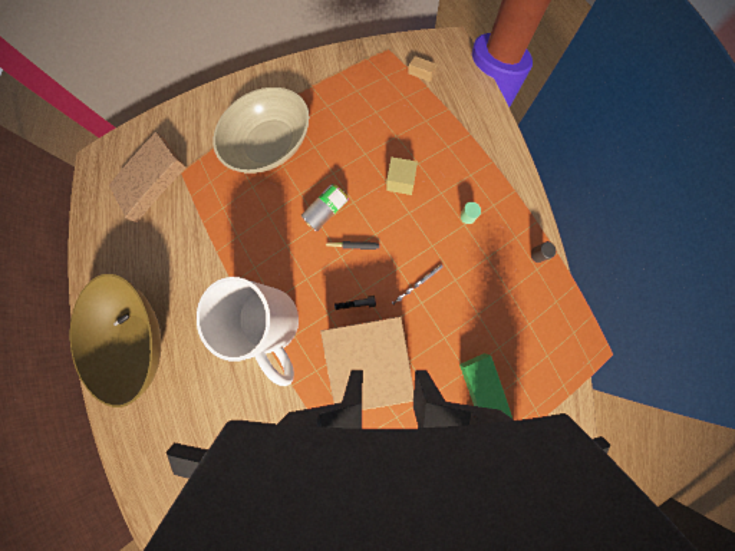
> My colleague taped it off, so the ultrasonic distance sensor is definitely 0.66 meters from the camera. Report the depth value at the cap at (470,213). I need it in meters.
Close to 0.334 meters.
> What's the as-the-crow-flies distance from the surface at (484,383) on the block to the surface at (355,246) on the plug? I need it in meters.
About 0.199 meters apart.
